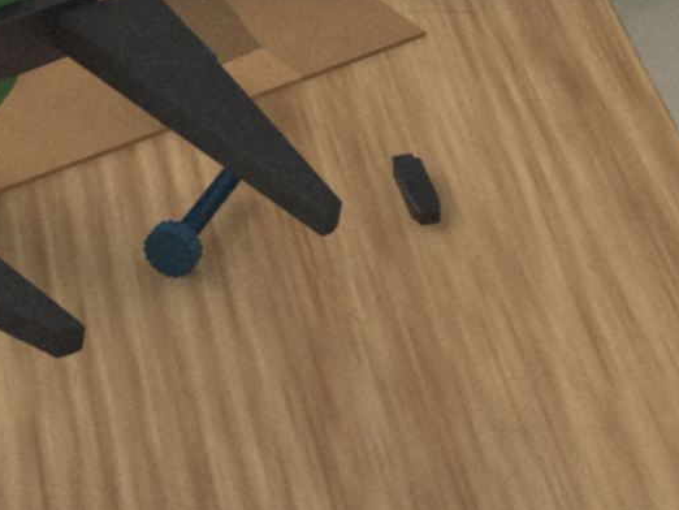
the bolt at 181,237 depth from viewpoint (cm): 95
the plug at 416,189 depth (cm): 99
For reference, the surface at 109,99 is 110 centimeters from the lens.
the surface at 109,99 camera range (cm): 110
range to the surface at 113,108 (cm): 109
